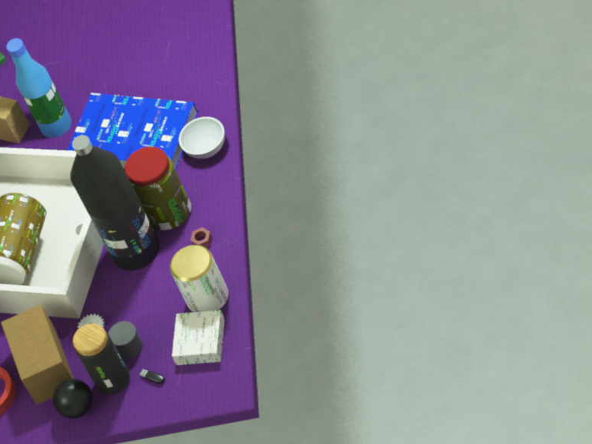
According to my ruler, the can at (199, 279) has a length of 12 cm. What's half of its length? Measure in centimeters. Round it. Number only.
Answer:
6
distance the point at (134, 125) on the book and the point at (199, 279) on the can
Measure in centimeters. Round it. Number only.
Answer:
45
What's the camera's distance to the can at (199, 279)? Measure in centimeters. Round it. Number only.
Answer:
397
